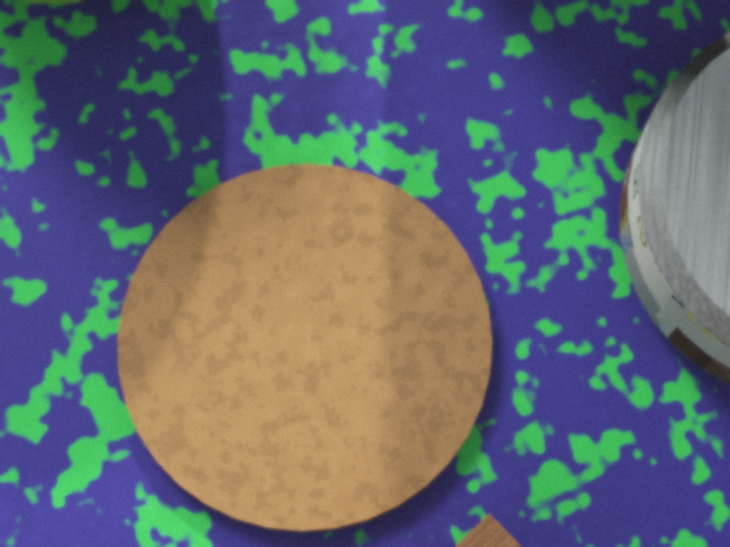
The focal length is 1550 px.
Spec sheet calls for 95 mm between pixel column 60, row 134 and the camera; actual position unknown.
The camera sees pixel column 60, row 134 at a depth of 373 mm.
